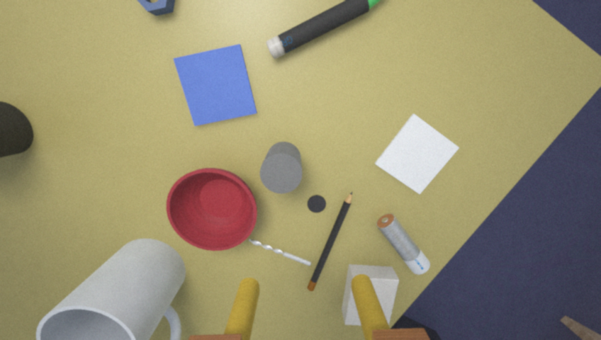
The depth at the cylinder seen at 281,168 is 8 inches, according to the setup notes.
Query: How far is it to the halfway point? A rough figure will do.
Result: 4 inches
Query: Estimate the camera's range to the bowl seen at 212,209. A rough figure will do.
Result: 10 inches
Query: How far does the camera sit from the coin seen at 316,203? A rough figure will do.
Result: 10 inches
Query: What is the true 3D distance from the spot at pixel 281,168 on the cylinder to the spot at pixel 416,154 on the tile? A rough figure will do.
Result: 5 inches
